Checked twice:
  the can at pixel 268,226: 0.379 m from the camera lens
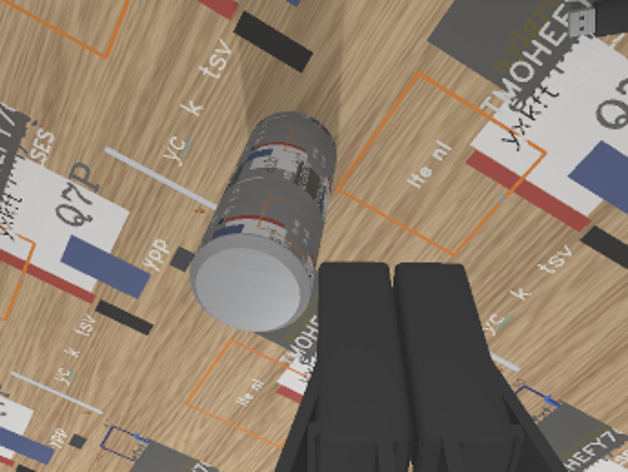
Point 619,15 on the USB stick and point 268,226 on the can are 0.281 m apart.
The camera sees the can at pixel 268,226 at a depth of 0.379 m.
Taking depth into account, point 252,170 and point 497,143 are 0.205 m apart.
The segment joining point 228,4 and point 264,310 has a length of 0.235 m.
